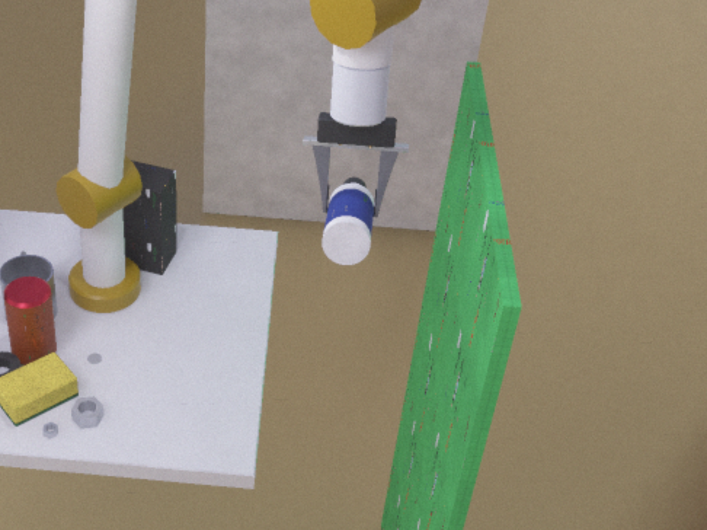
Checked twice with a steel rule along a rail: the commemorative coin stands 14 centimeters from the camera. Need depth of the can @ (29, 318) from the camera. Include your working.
Physical span ≈ 6.2 cm
Endpoints: (8, 323), (53, 317)
Span in pixels = √((53 − 8)² + (323 − 317)²) = 45 px
Focal length ≈ 1090 px
Distance = focal length × physical span / span in pixels = 1090 × 6.2 / 45 = 150.2 cm
